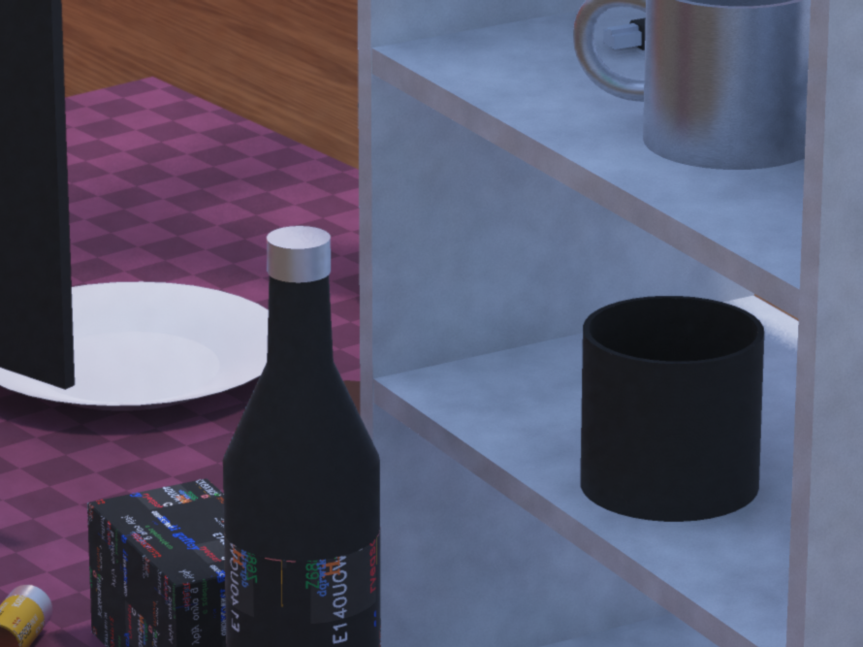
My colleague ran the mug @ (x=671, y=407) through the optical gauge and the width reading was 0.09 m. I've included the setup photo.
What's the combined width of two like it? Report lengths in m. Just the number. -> 0.18
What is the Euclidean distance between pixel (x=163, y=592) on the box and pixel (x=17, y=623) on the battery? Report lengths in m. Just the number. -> 0.12
